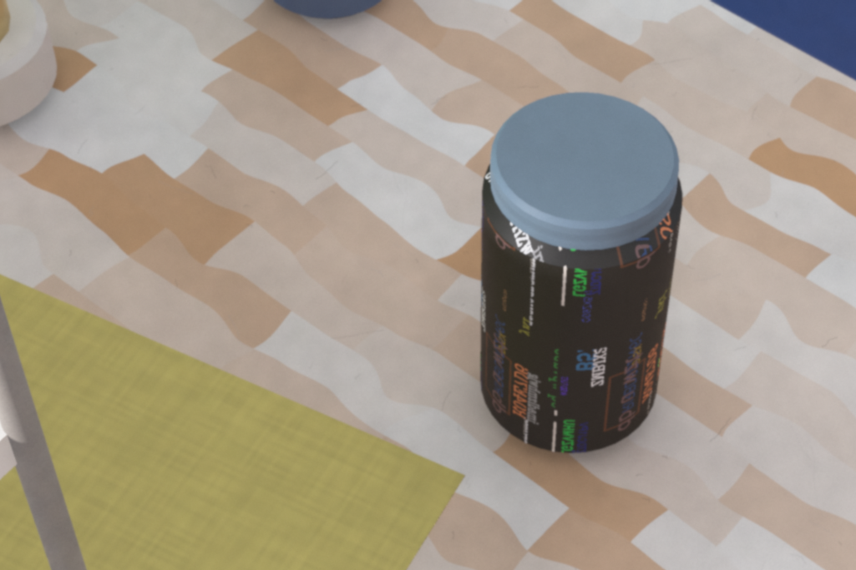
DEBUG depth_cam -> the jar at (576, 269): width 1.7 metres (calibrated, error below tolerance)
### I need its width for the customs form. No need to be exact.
1.7 metres can't be right. It looks like about 0.07 metres.

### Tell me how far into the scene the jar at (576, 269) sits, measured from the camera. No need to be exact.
0.64 metres

